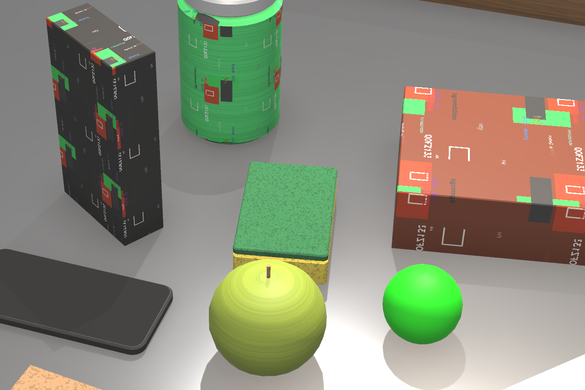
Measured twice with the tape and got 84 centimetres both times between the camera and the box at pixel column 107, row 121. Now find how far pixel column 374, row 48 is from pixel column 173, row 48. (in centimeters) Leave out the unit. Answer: 17.5
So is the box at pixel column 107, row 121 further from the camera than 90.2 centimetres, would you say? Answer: No.
